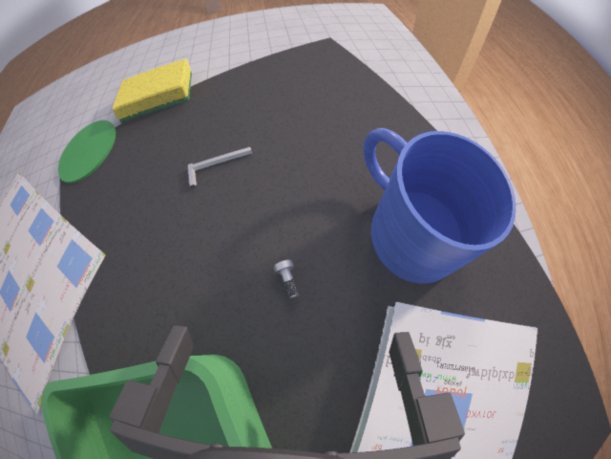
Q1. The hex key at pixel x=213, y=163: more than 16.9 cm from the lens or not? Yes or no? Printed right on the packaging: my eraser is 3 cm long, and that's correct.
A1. yes

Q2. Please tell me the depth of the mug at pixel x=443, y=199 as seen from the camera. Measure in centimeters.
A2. 23.9

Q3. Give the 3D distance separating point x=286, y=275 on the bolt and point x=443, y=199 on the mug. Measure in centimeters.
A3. 15.5

